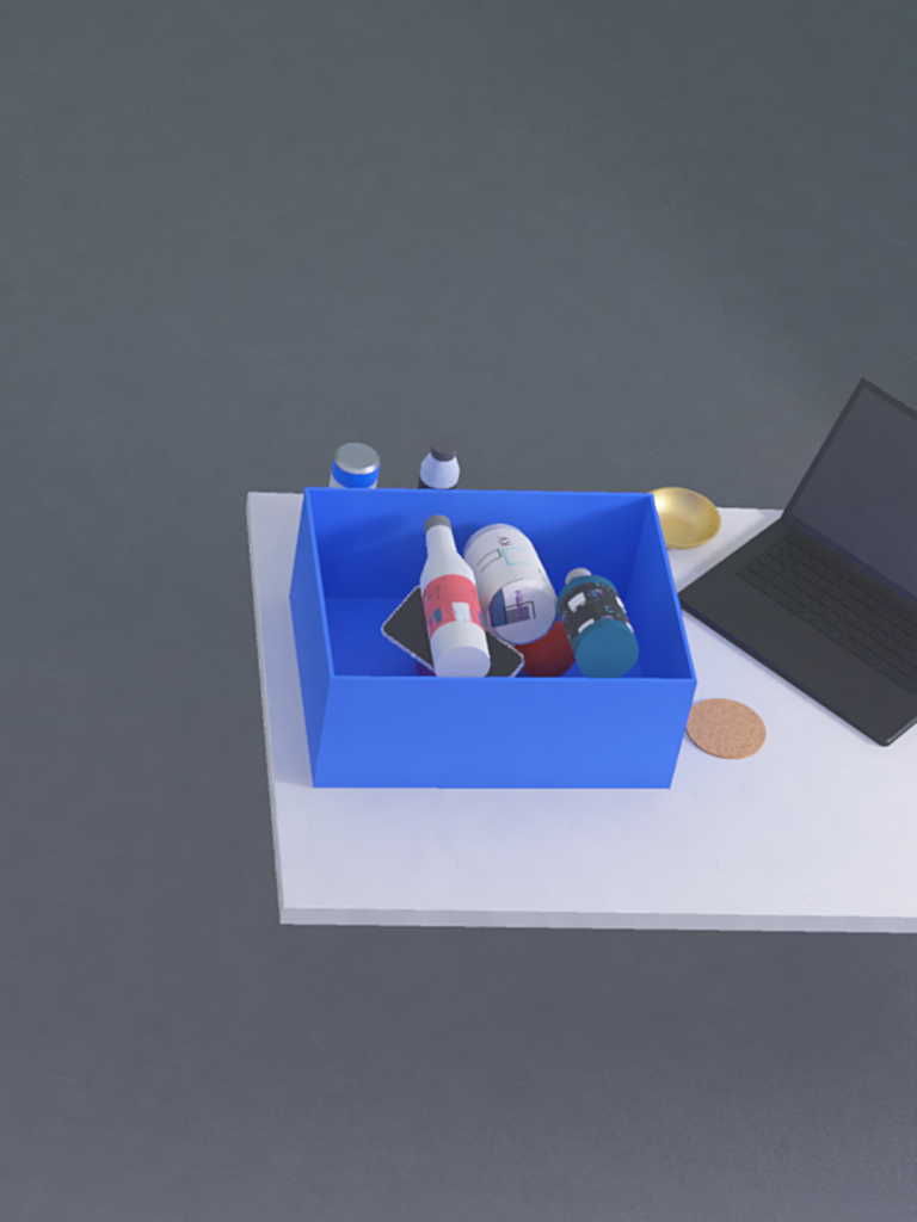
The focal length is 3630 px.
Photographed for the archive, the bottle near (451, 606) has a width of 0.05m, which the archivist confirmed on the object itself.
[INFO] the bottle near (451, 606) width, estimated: 0.05m
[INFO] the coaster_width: 0.08m
